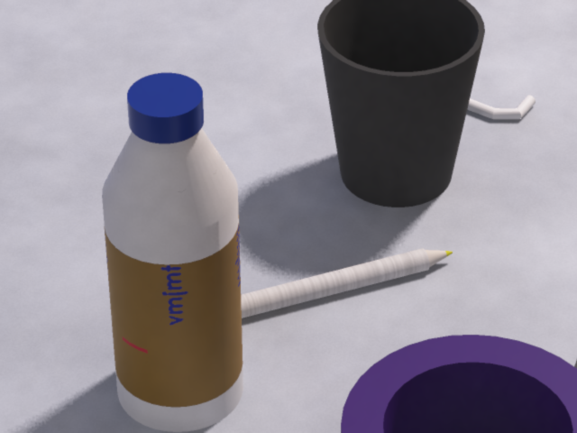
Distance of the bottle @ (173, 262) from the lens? approx. 855 mm
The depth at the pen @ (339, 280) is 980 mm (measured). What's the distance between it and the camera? 980 mm
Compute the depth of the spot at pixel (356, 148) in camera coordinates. approx. 1017 mm
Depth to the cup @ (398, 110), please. approx. 988 mm
